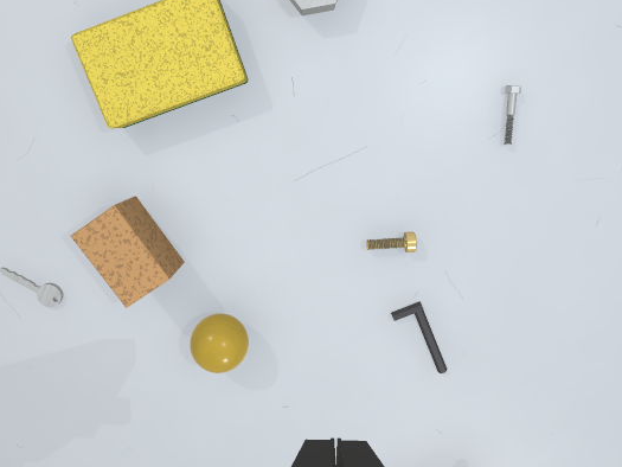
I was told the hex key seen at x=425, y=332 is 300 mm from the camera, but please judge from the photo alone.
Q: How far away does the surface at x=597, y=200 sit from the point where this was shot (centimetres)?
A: 37.5
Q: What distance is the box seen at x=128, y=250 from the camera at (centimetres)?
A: 33.4
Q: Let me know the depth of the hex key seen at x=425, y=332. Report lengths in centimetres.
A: 38.9
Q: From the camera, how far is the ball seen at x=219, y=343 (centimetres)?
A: 35.3
